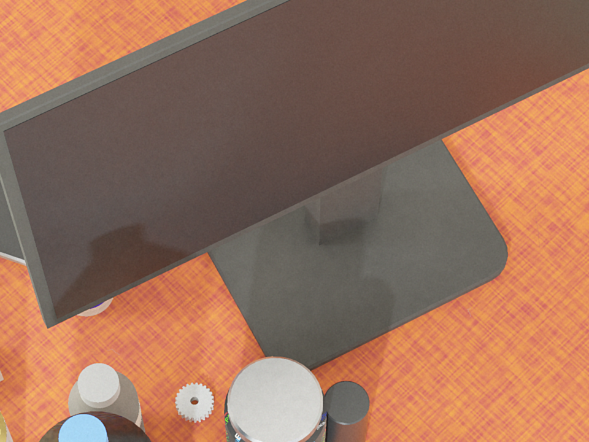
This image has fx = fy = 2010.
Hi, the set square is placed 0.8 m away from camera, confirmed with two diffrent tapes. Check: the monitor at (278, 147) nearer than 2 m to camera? yes
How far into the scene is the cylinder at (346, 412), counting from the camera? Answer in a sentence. The z-distance from the camera to the cylinder at (346, 412) is 1.5 m.
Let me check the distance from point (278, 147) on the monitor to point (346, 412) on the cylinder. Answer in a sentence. The straight-line distance between point (278, 147) on the monitor and point (346, 412) on the cylinder is 0.2 m.
